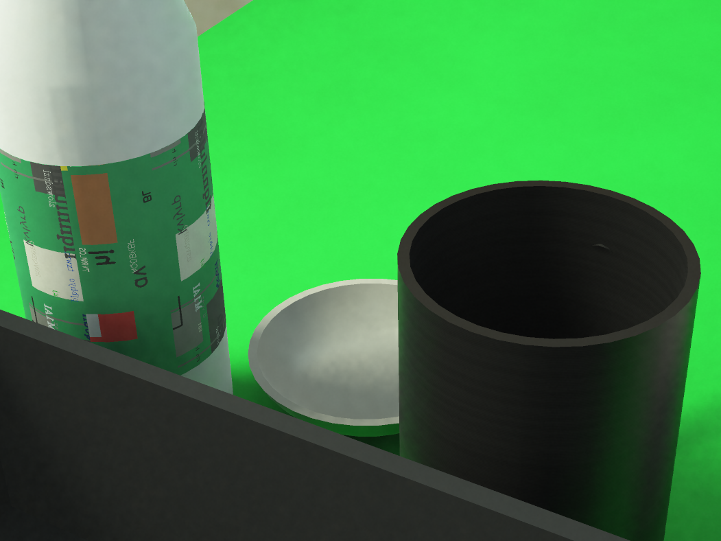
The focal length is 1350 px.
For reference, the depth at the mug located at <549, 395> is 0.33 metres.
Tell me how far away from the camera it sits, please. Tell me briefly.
Depth: 0.33 metres.
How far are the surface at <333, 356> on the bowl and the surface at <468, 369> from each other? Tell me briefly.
0.159 metres
